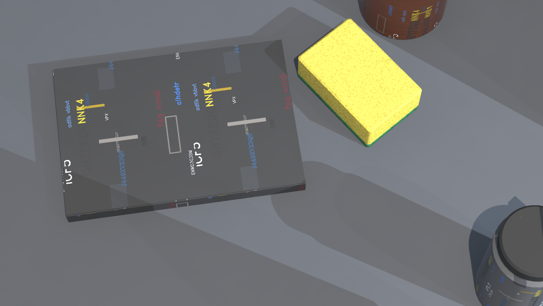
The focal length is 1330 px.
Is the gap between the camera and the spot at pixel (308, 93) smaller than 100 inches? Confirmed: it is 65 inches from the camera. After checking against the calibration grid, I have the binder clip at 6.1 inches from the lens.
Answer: Yep.
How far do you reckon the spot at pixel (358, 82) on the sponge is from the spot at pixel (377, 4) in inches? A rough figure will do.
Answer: 4
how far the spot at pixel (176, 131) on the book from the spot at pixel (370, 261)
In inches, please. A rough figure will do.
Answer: 11
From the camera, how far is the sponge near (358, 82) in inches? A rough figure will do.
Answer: 63
